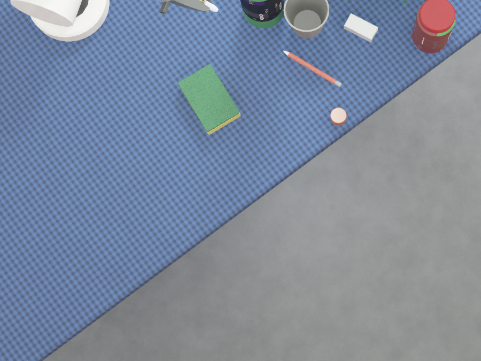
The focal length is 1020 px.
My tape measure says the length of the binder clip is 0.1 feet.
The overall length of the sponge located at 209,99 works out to 0.4 feet.
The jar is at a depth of 5.6 feet.
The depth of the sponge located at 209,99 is 5.9 feet.
